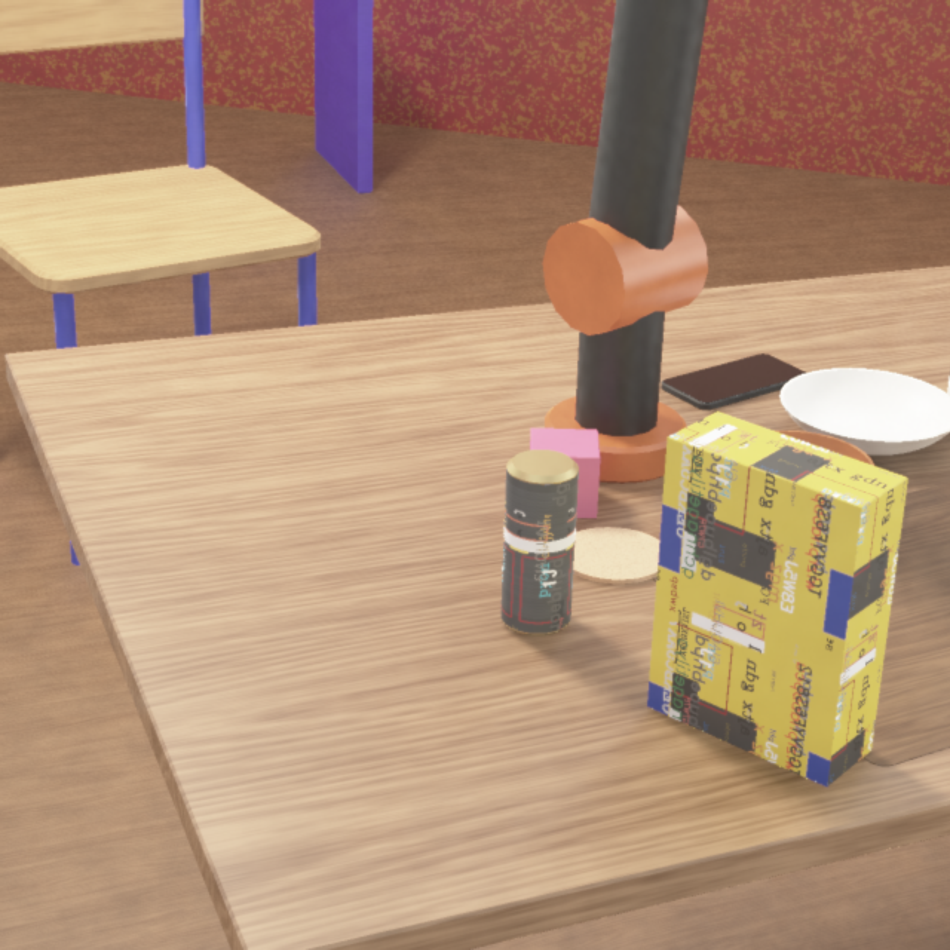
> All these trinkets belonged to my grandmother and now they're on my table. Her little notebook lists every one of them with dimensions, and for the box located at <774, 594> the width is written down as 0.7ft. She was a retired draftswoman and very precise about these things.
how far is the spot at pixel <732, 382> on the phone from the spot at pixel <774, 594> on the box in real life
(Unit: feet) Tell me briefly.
2.9ft
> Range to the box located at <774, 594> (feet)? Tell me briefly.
5.6ft from the camera.
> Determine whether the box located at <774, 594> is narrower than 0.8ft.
yes
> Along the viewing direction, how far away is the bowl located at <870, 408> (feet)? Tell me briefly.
That's 8.2ft.
